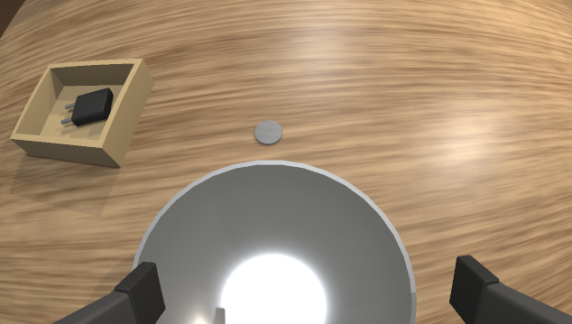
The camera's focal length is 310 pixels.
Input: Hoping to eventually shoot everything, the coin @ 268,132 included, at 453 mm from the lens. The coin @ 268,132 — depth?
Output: 260 mm
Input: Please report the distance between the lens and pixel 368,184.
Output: 240 mm
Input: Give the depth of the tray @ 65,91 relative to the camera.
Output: 290 mm
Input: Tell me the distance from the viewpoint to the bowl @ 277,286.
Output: 202 mm
